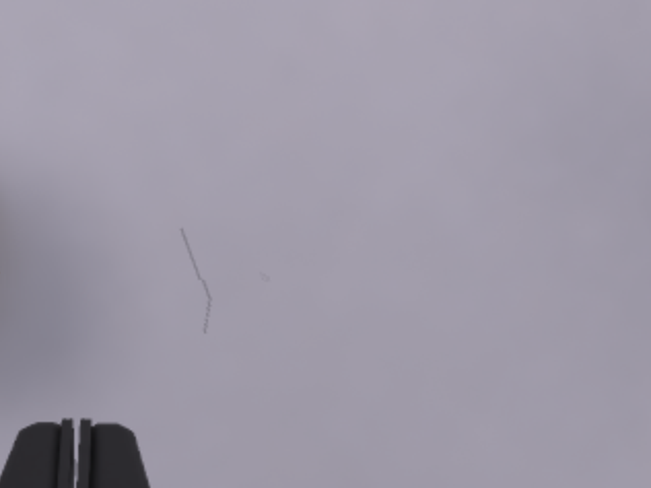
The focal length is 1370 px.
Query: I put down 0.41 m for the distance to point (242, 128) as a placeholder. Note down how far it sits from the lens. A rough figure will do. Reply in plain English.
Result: The camera is separated from point (242, 128) by 0.33 m.
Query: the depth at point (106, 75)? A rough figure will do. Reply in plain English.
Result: The z-distance from the camera to point (106, 75) is 0.33 m.
